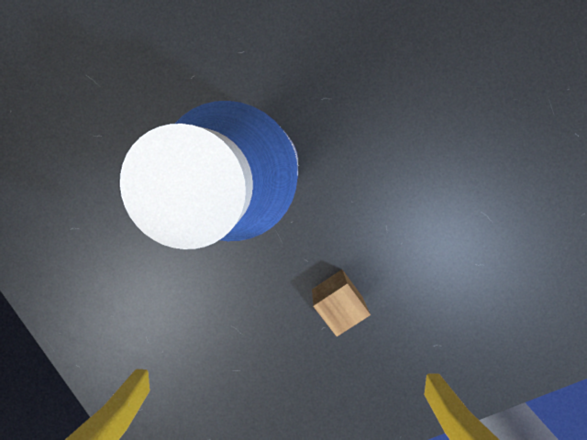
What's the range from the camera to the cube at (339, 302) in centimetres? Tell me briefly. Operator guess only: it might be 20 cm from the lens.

Around 24 cm.

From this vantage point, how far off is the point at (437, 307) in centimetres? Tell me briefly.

Its depth is about 27 cm.

